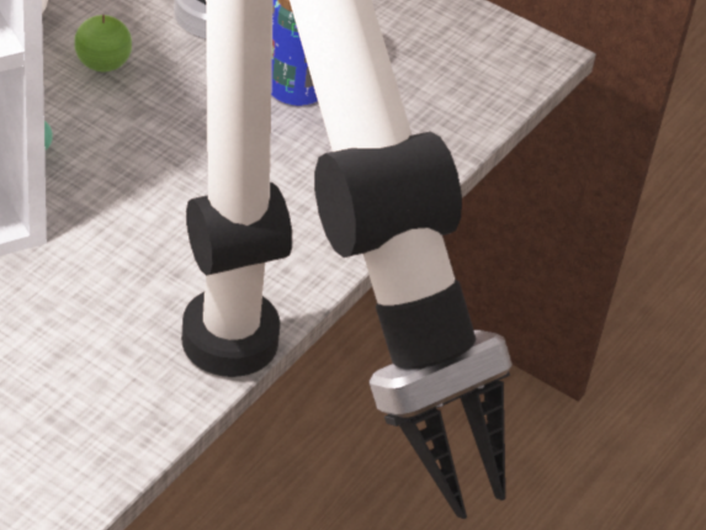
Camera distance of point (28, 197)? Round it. 185 centimetres
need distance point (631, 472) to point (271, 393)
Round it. 57 centimetres
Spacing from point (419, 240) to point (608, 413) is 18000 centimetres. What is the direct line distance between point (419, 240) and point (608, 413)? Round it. About 176 centimetres, going by the photo. Is 18000 centimetres a typo?
